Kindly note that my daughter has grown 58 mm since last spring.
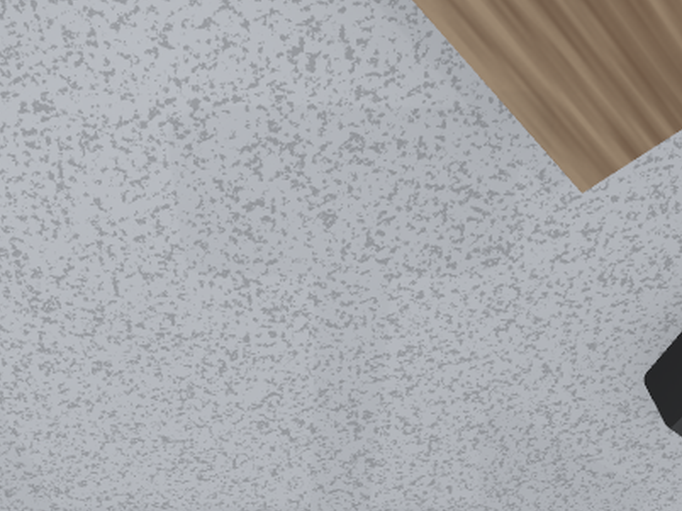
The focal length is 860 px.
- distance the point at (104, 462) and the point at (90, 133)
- 94 mm
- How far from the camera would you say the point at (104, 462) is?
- 204 mm
